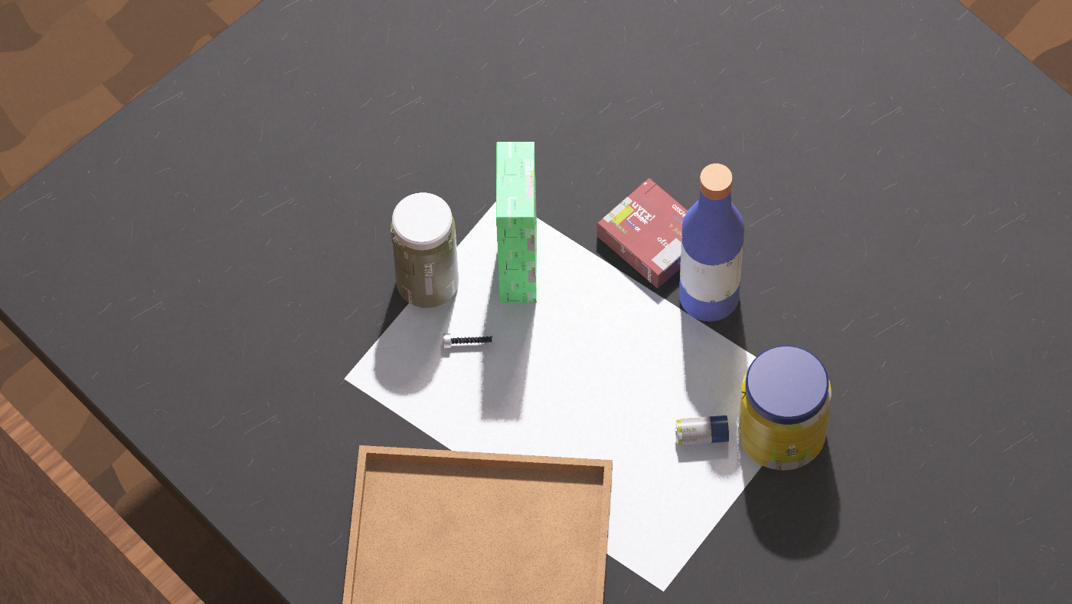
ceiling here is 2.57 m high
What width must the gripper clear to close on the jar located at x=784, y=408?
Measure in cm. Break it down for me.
Distance ~ 333.3 cm
Endpoints: (740, 404), (828, 411)
Apparent size = sqrt((828 - 740)**2 + (411 - 404)**2) = 88 px
Focal length ~ 3500 px
Physical size = distance * apparent size / focal length = 333.3 * 88 / 3500 = 8.4 cm
